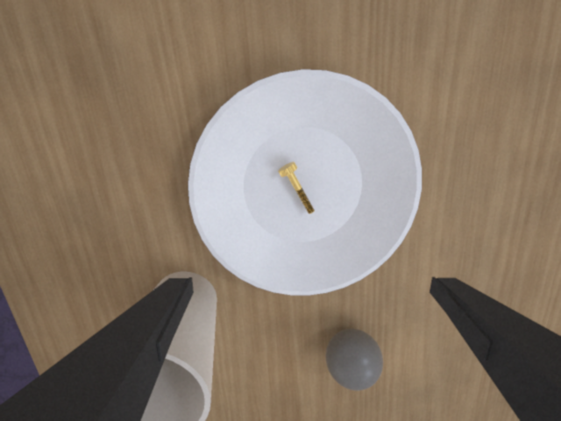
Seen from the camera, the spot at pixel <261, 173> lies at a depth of 8 inches.
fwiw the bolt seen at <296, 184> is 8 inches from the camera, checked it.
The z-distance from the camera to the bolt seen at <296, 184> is 8 inches.
